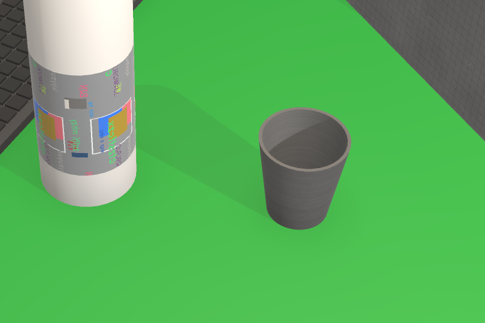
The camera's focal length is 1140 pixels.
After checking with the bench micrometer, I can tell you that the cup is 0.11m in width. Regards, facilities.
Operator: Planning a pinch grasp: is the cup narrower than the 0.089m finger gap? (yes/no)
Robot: No
